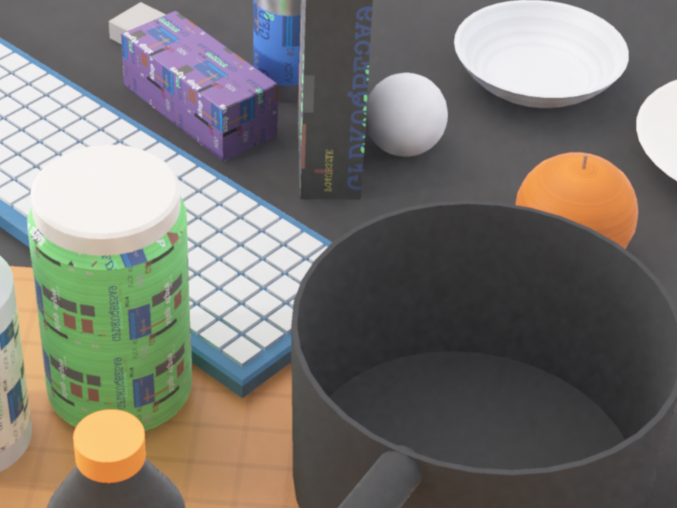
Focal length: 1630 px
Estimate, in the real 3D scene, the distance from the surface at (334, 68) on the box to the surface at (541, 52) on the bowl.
25.7 cm.
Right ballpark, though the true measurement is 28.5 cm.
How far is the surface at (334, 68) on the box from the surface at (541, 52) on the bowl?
28.5 cm.
